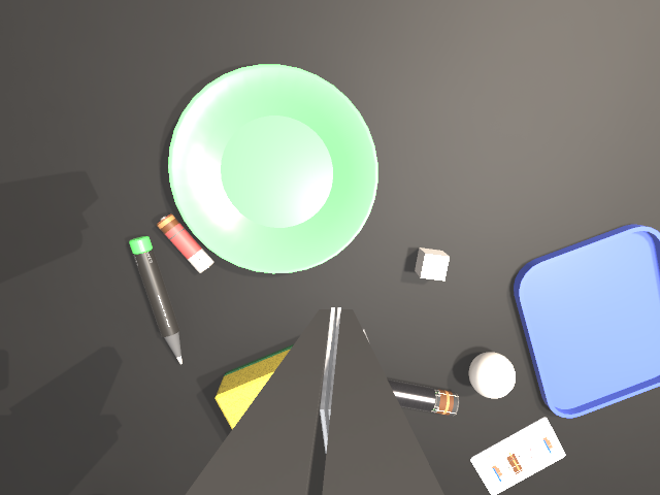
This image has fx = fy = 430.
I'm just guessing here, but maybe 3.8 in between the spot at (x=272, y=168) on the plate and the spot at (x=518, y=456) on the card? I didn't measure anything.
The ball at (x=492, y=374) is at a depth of 14 in.
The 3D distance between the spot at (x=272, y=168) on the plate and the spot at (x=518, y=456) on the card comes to 14.3 in.
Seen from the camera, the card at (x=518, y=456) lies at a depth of 16.4 in.
